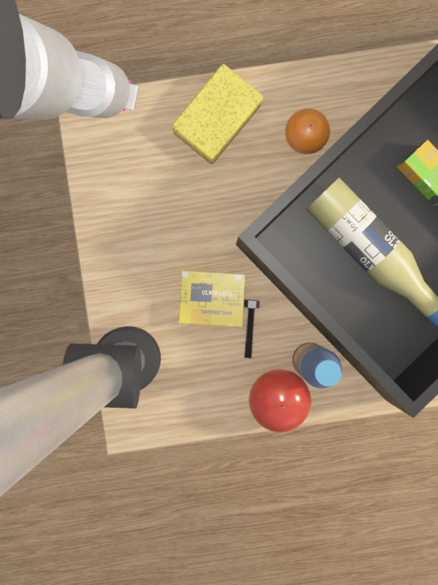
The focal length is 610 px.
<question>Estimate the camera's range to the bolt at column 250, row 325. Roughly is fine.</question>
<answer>approx. 33 inches</answer>
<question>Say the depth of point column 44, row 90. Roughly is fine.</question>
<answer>approx. 15 inches</answer>
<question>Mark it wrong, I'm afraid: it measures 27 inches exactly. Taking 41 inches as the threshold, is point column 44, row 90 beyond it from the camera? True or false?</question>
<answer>false</answer>
